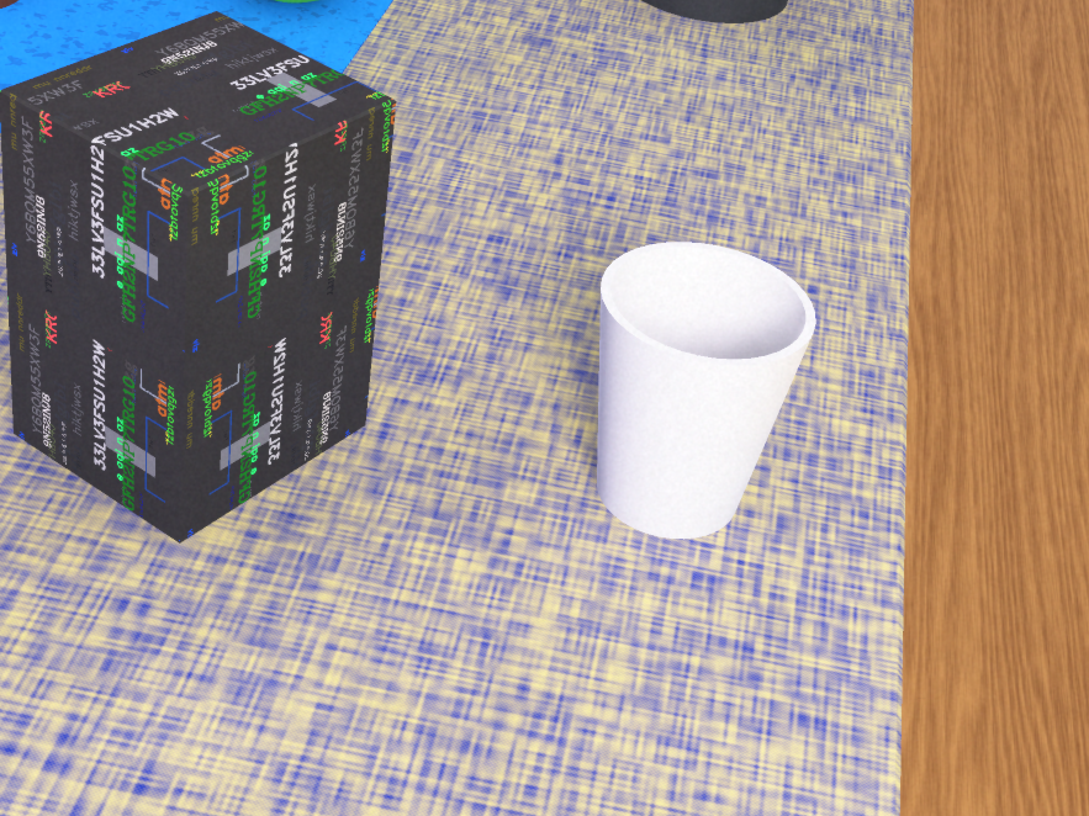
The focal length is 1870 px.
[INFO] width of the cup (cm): 5.7
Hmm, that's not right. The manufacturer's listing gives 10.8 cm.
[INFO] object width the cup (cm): 10.8
